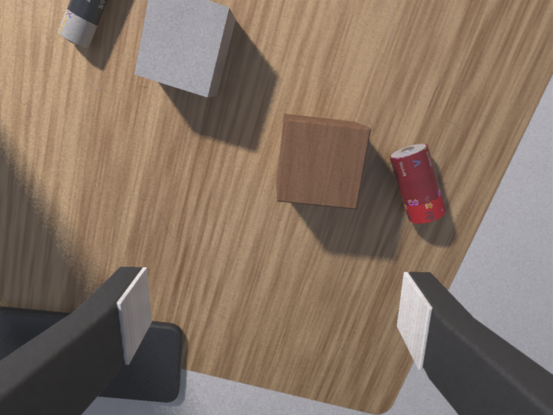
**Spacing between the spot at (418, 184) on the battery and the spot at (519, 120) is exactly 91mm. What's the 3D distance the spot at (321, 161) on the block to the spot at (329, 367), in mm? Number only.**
199

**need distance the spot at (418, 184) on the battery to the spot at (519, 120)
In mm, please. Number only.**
91

